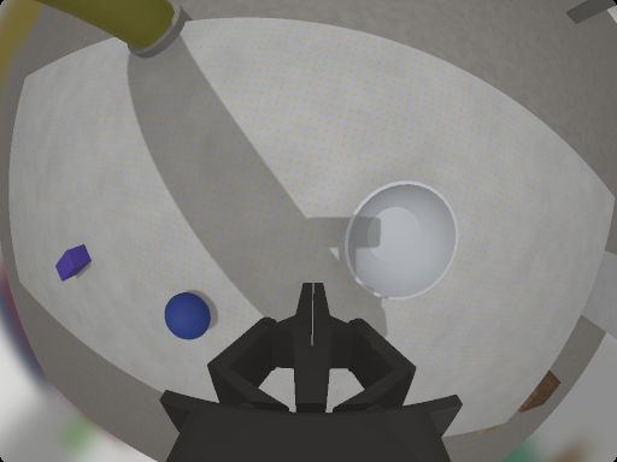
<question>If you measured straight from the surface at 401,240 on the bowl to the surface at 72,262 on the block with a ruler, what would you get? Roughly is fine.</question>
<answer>46cm.</answer>
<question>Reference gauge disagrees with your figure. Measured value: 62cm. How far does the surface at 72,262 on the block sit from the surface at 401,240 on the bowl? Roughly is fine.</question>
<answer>62cm.</answer>
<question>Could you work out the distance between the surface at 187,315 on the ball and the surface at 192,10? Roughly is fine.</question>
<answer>213cm.</answer>
